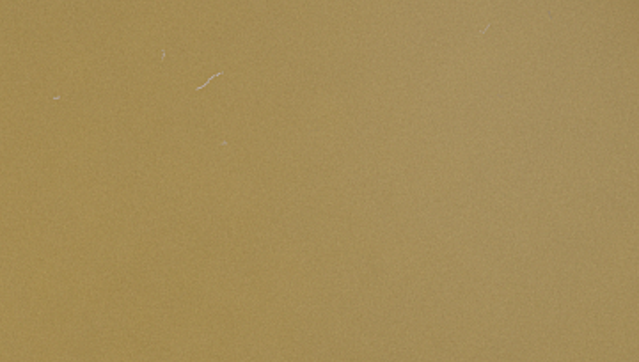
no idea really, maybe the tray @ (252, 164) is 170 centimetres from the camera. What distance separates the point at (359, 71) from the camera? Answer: 17 centimetres
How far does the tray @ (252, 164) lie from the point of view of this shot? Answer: 17.1 centimetres
